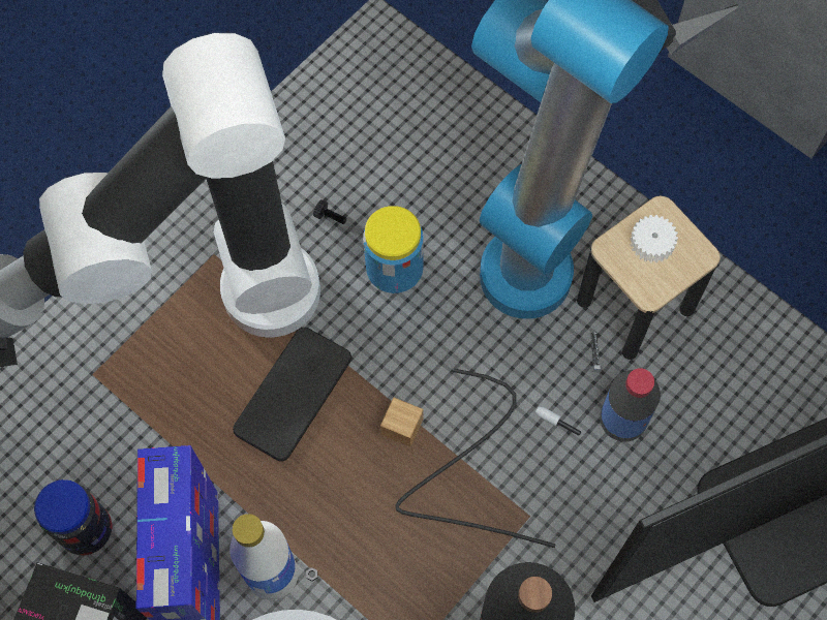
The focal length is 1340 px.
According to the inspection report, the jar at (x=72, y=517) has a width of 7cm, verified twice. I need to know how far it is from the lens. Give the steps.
Real span = 7.0 cm (as stated)
Opposite edges: (52, 537), (93, 496)
Span in the image = sqrt((93 - 52)^2 + (537 - 496)^2) = 58 px
Depth = focal length * real span / span in the image = 1340 * 7.0 / 58 = 161.7 cm
